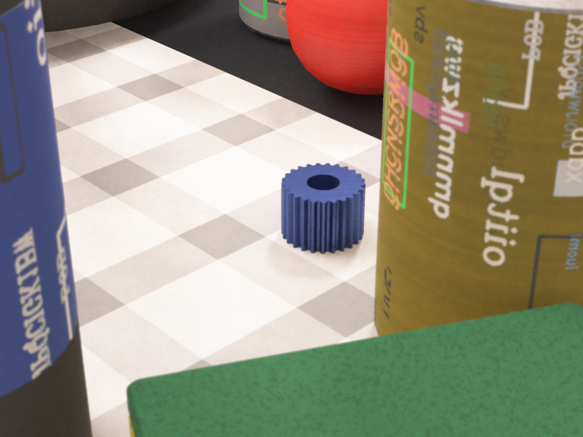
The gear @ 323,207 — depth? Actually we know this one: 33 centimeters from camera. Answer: 33 centimeters
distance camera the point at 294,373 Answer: 22.3 centimeters
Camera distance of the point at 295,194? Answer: 33.4 centimeters
